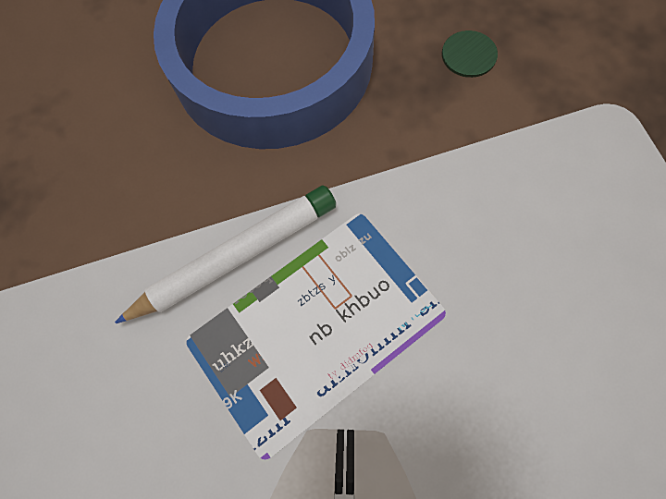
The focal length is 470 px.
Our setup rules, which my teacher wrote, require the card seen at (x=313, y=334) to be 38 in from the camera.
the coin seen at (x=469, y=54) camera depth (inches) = 8.4
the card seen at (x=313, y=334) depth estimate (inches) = 6.9
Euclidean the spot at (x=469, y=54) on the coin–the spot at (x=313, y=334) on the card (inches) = 5.7
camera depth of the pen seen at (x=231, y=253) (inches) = 7
